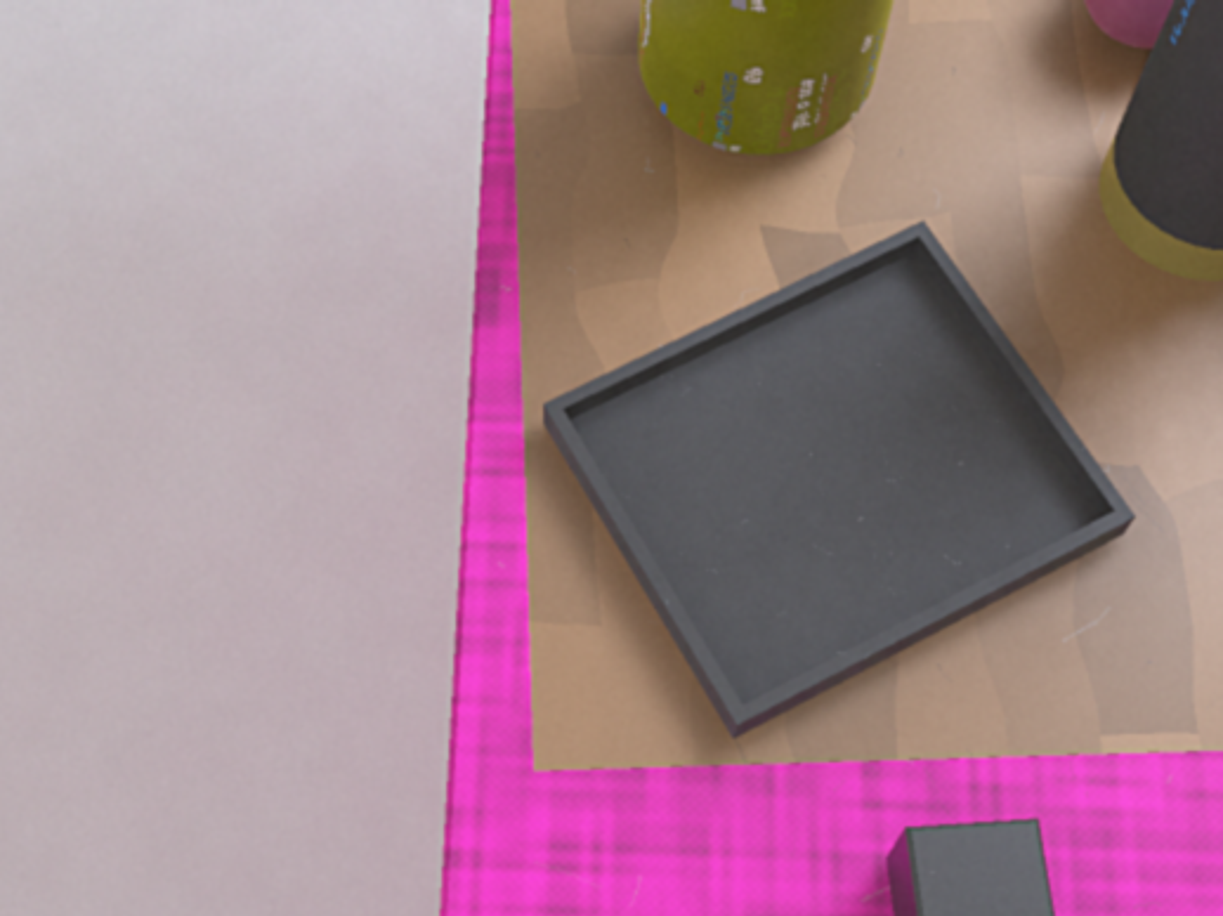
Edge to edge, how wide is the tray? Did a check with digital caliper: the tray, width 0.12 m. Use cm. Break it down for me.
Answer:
True size = 12.0 cm (as stated)
No estimate is needed, so the answer is 12.0 cm.
